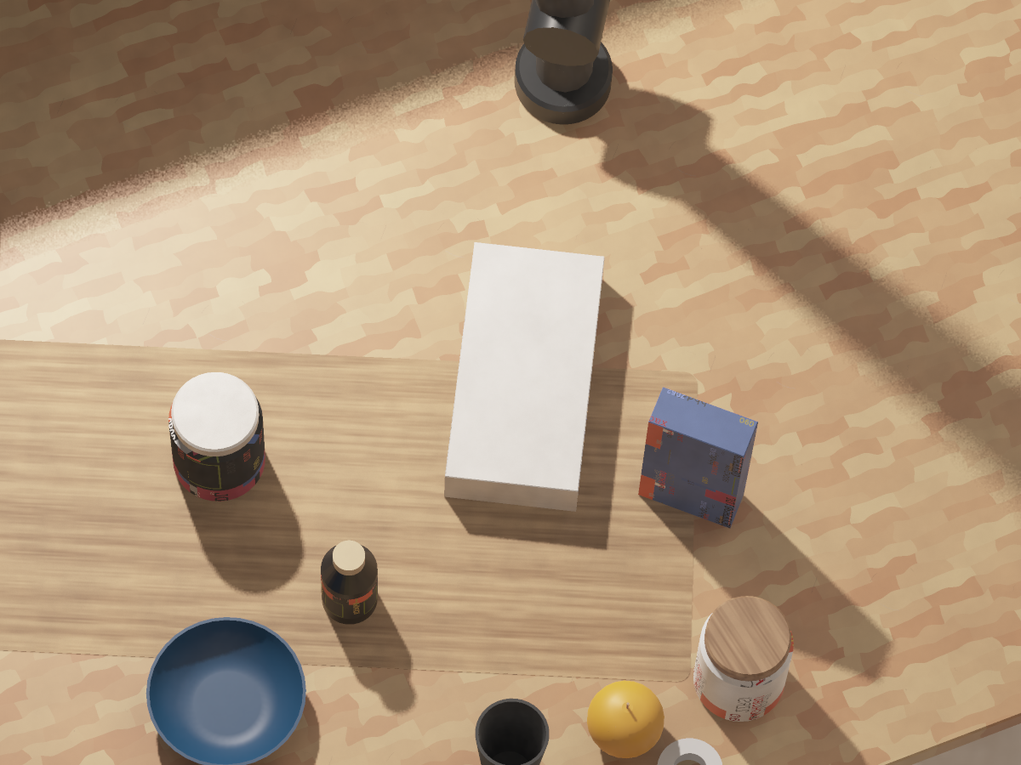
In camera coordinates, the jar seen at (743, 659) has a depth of 4.02 meters.
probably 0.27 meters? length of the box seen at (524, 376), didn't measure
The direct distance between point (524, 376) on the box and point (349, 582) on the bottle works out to 0.28 meters.
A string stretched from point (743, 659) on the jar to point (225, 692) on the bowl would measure 0.49 meters.
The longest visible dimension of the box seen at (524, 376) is 0.25 meters.
